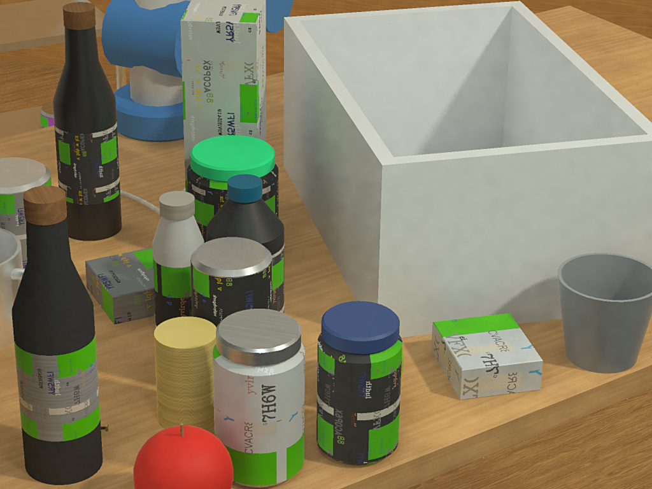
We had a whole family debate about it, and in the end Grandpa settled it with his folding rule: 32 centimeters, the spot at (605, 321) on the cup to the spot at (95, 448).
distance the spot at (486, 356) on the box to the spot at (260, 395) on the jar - 18.1 centimeters
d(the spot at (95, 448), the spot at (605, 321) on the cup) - 32 centimeters
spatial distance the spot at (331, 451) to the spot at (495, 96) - 46.3 centimeters
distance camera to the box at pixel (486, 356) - 99.2 centimeters
